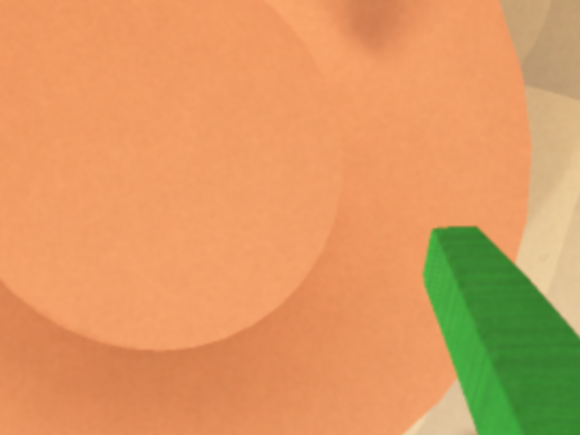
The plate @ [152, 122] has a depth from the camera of 17.2 cm.
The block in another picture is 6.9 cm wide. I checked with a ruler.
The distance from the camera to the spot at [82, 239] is 18.2 cm.
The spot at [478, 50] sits 15 cm from the camera.
